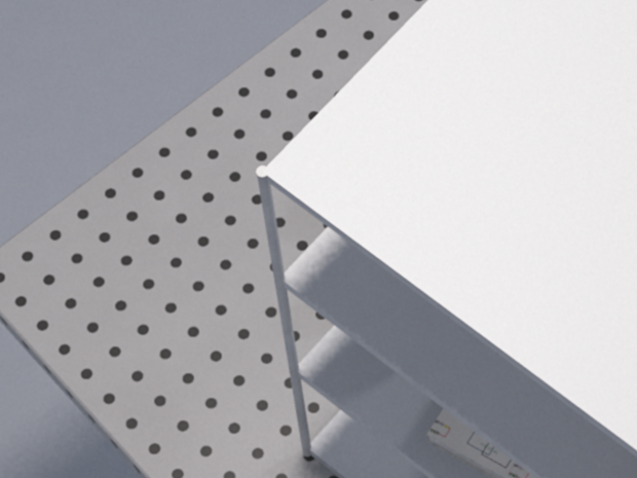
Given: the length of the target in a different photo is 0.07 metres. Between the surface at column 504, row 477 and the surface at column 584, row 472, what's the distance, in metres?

0.17 metres.

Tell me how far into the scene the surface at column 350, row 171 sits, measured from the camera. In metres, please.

1.7 metres.

